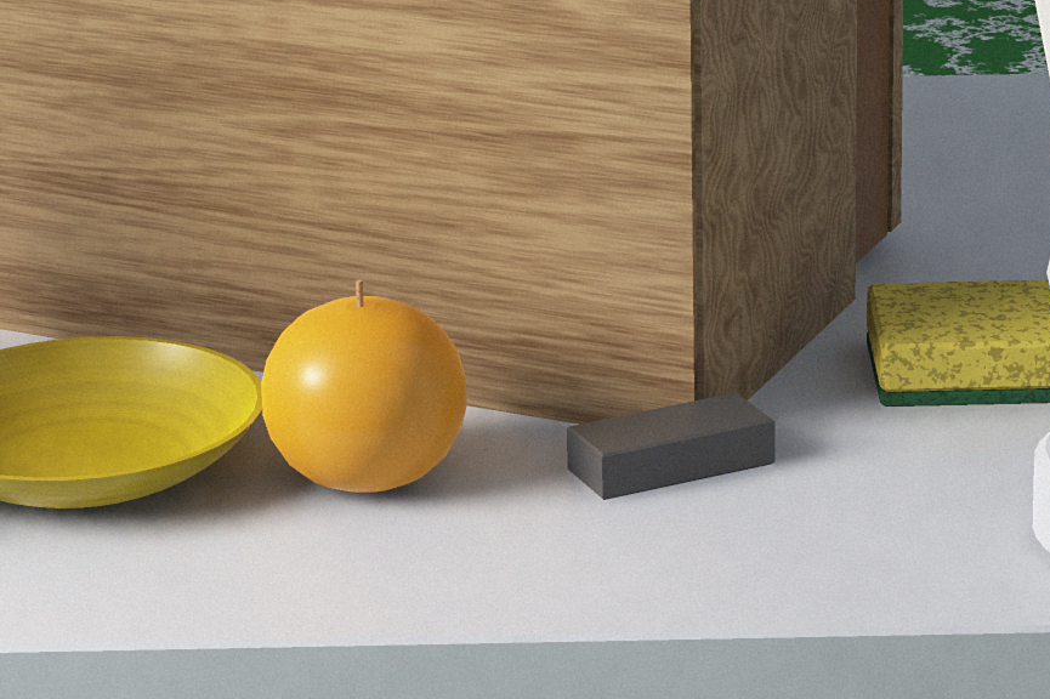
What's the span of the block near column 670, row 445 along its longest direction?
8 cm
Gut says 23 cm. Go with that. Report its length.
8 cm
